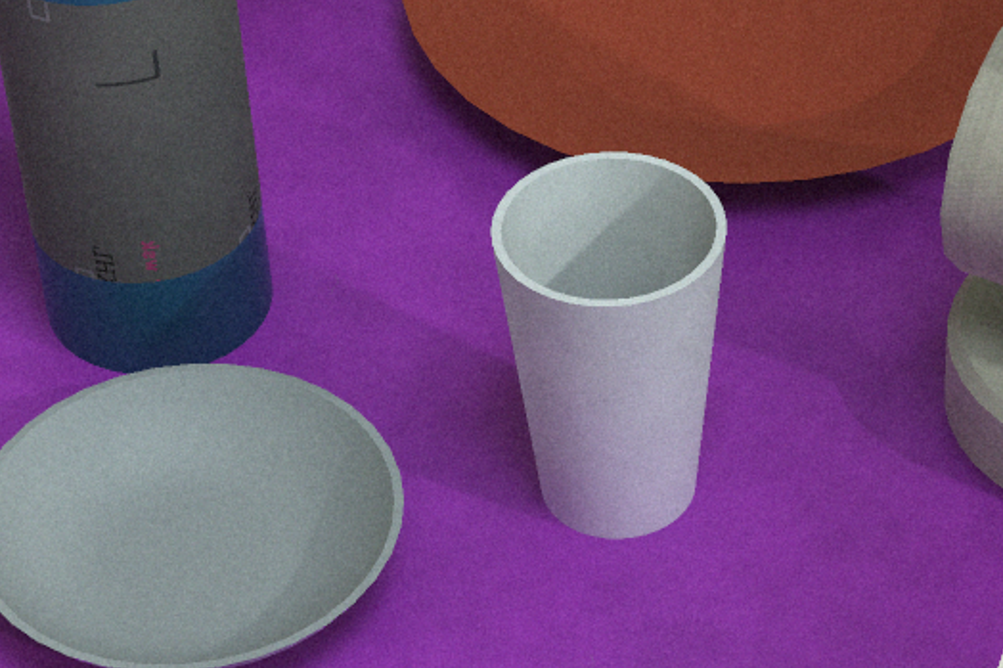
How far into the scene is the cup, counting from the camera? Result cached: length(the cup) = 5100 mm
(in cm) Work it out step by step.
5100 mm can't be right, so I'll go by the picture.
Physical span ≈ 11.8 cm
Edges: (593, 154), (667, 524)
Span in pixels = √((667 − 593)² + (524 − 154)²) = 377 px
Focal length ≈ 3750 px
Distance from the camera = focal length × physical span ÷ span in pixels = 3750 × 11.8 ÷ 377 = 117.4 cm
